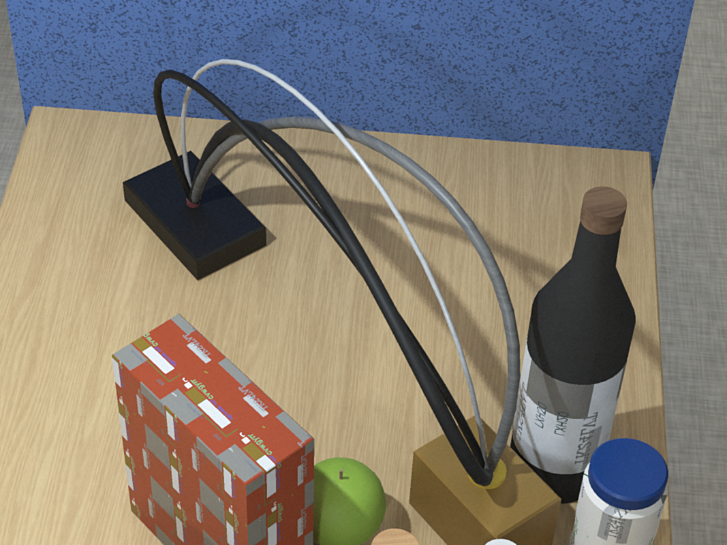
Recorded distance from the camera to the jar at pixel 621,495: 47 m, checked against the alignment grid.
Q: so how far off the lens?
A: That 47 m doesn't fit this picture. I'd estimate 47.1 inches.
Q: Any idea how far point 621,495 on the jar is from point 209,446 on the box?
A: The distance is about 11.9 inches.
